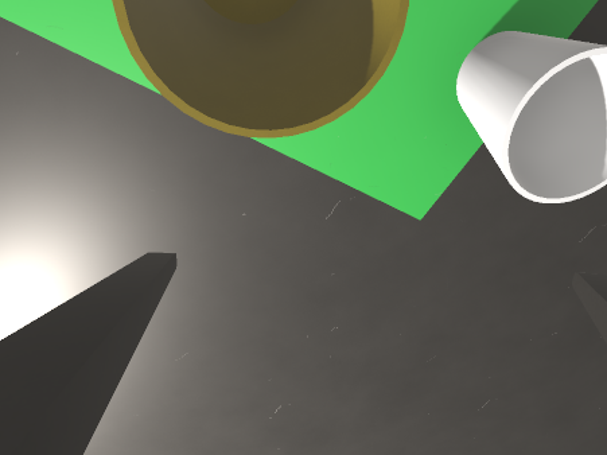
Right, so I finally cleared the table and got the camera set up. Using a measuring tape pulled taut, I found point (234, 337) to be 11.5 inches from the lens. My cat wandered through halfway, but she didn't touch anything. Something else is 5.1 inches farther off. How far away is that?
That comes to 16.6 inches.

